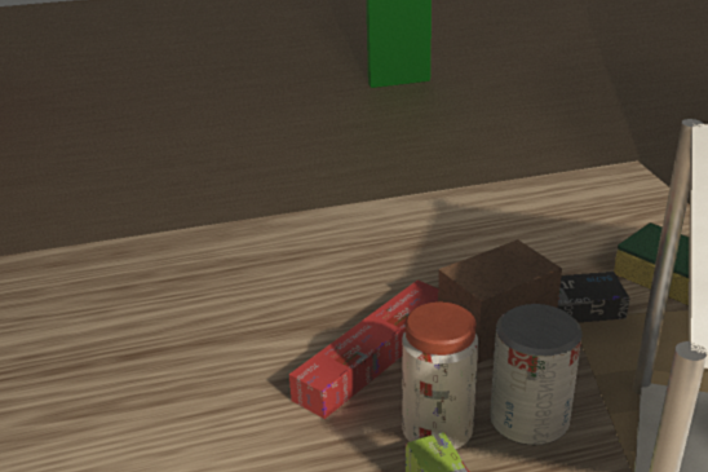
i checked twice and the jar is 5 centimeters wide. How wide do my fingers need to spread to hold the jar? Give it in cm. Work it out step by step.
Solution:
True size = 5.0 cm (given)
No estimate is needed, so the answer is 5.0 cm.
